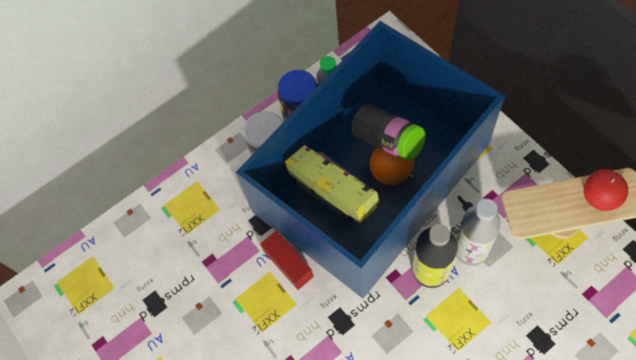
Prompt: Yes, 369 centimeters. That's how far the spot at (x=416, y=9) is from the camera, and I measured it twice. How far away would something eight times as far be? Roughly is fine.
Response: 2952 centimeters

